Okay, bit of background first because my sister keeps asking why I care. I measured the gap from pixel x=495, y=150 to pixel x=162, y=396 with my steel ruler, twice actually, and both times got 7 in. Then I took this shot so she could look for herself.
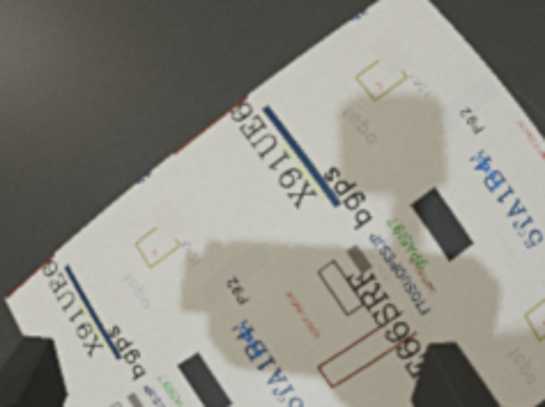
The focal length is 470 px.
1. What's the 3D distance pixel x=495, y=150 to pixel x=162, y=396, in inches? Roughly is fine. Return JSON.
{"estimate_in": 7}
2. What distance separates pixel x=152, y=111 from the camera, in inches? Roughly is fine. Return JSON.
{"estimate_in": 8}
